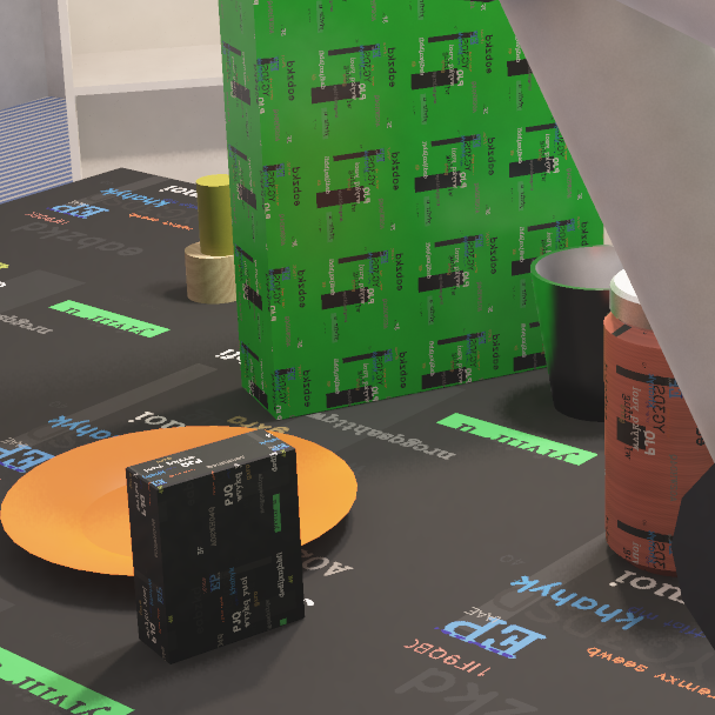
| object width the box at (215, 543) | 7.4 cm |
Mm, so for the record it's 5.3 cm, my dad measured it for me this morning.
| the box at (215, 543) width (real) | 5.3 cm |
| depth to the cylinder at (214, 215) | 95.2 cm |
